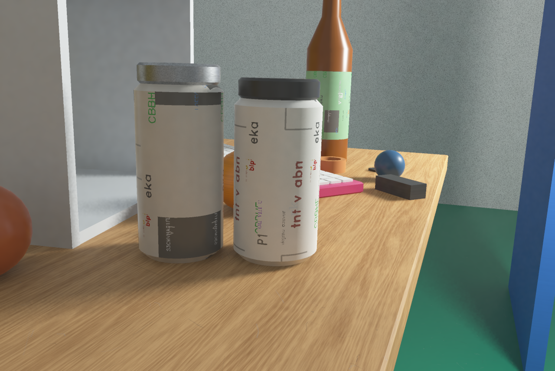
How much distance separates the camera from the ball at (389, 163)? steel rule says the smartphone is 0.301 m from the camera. ~0.709 m
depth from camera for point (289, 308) ~0.322 m
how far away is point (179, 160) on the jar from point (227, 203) ~0.167 m
